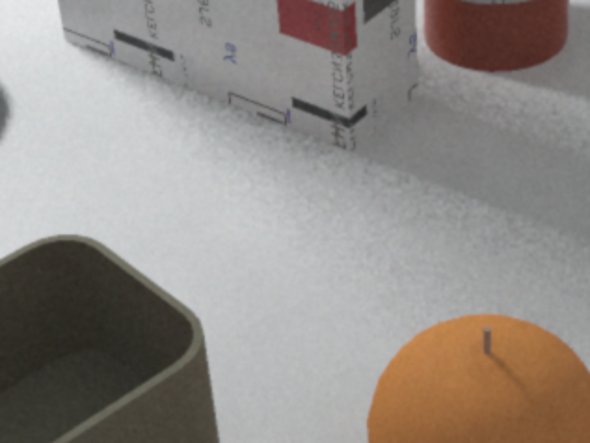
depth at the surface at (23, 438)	571 millimeters
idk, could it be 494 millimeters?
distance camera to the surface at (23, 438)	571 millimeters
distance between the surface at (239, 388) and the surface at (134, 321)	51 millimeters
